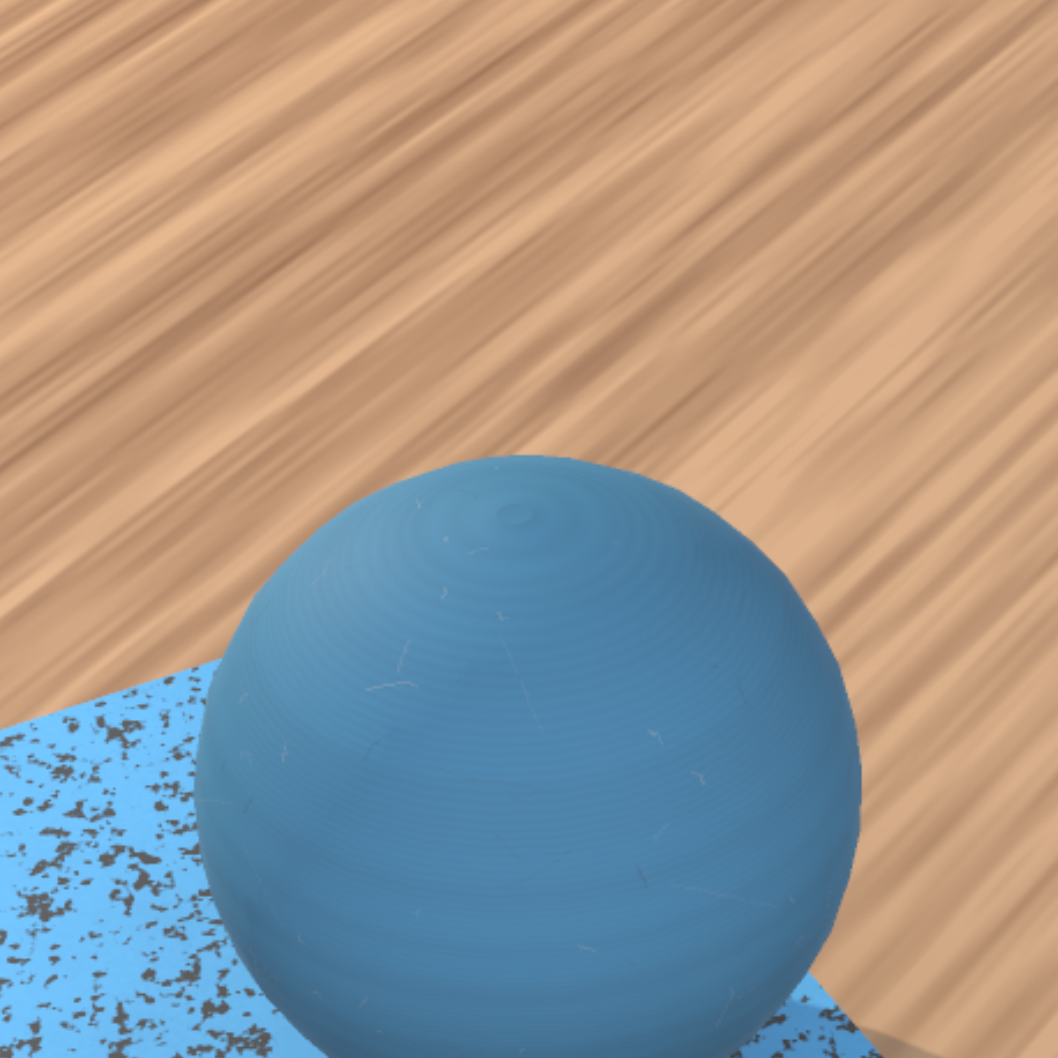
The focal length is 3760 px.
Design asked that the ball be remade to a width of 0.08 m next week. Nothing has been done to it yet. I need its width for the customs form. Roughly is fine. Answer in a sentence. Measured across, the ball comes to 0.05 m.
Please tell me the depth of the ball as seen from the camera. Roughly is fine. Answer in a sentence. The distance from the camera to the ball is 0.29 m.
